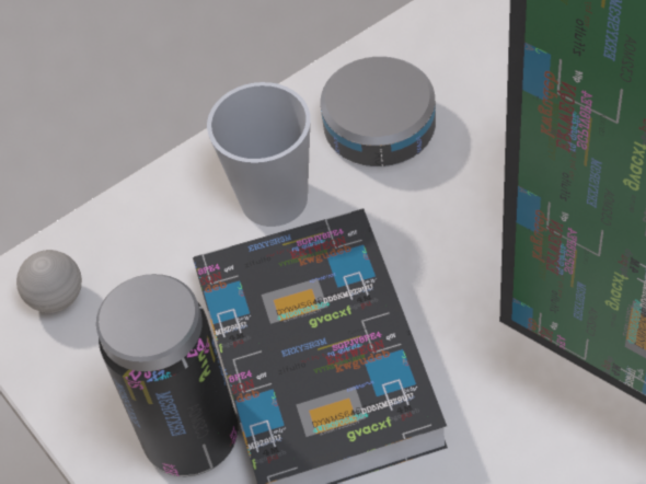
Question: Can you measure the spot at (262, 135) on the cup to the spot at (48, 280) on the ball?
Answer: Roughly 179 millimetres

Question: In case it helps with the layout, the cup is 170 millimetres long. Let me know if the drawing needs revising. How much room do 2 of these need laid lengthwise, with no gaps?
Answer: 340 millimetres

